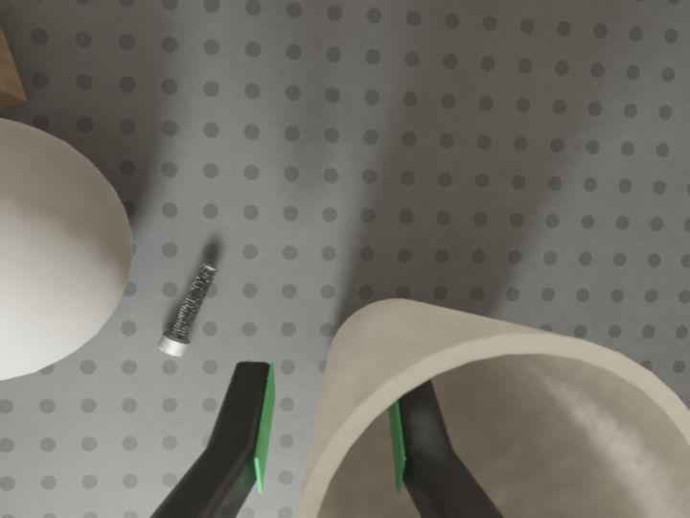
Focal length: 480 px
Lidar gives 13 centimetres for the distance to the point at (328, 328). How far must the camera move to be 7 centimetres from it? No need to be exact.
That comes to 6 centimetres.
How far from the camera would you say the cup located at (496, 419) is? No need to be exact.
It's 11 centimetres away.
